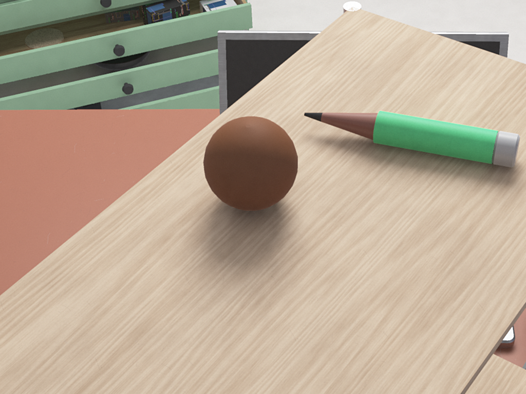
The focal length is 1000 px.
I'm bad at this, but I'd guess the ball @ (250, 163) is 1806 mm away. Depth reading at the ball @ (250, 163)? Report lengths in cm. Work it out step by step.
Actual span ≈ 4.2 cm
Endpoints: (203, 163), (297, 163)
Apparent span = 297 − 203 = 94 px
Depth = focal length × actual span ÷ apparent span = 1000 × 4.2 ÷ 94 = 44.7 cm
